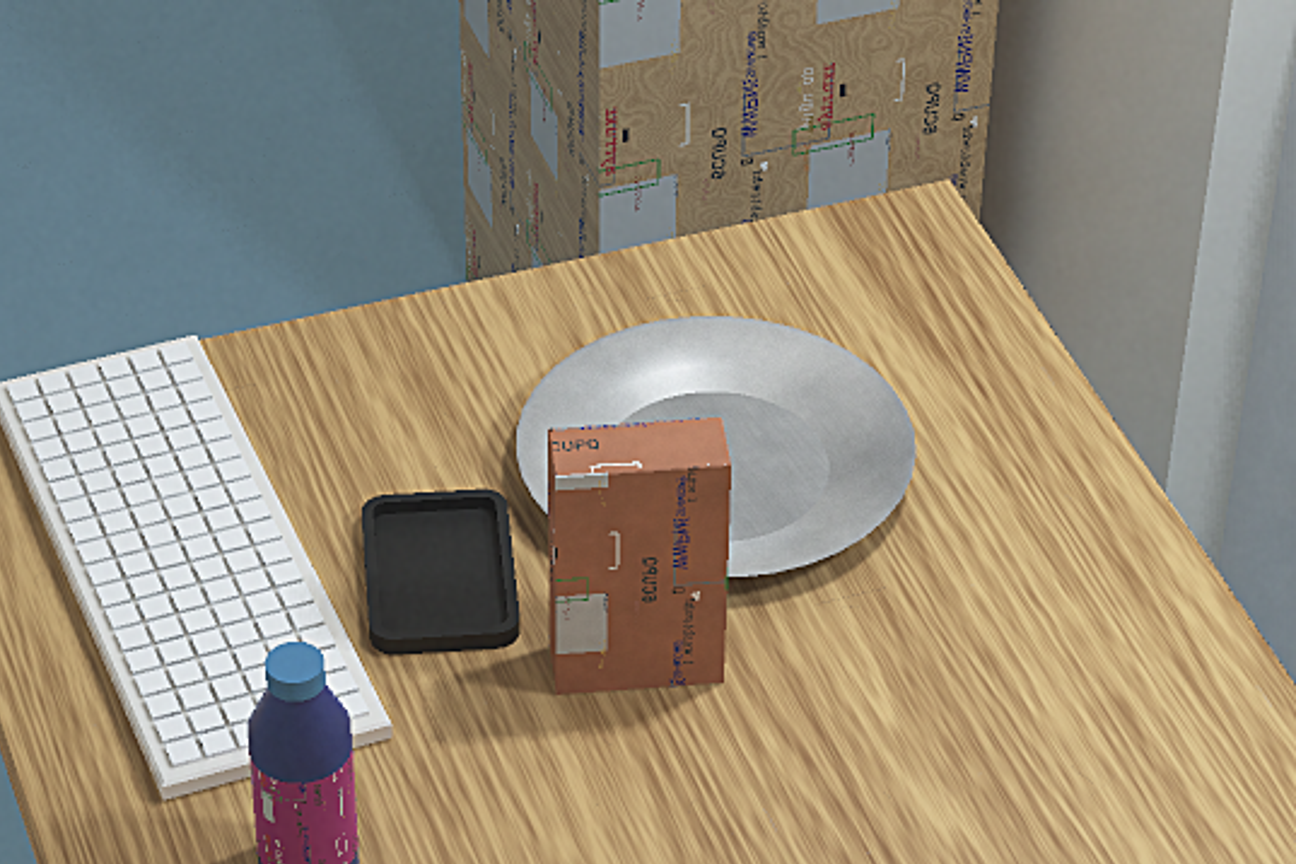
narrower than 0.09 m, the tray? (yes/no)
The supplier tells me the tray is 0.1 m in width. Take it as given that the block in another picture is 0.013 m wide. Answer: no
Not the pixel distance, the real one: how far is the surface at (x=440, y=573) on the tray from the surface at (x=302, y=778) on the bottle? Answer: around 0.33 m
